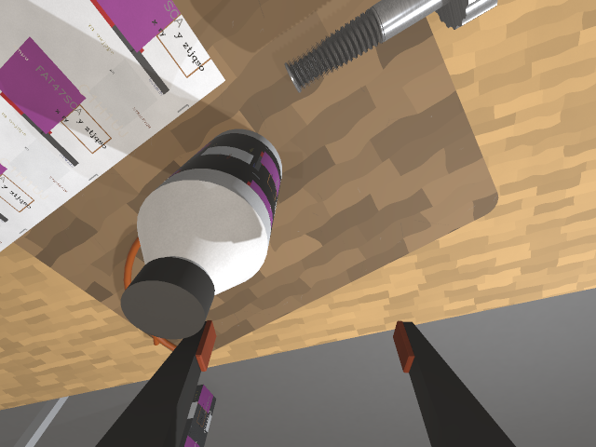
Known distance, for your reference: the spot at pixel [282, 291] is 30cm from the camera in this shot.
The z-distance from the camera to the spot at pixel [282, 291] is 30cm.
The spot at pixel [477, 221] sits 25.3cm from the camera.
